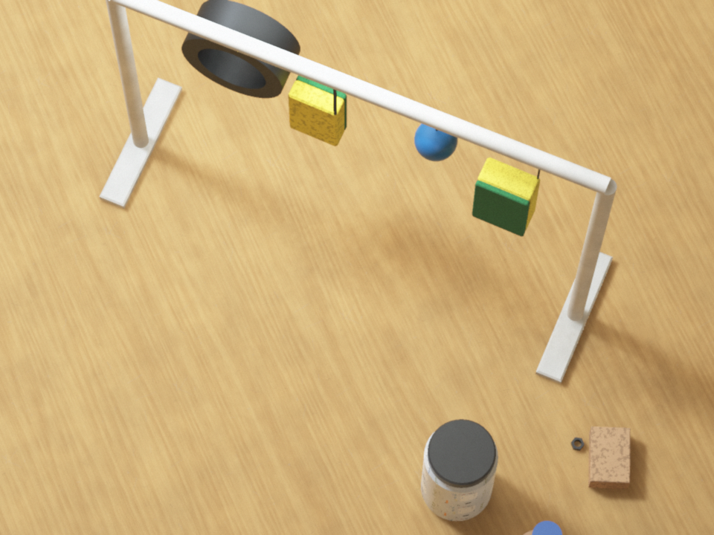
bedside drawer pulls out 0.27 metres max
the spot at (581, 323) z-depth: 2.9 metres
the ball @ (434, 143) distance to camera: 2.6 metres
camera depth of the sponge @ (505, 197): 2.6 metres
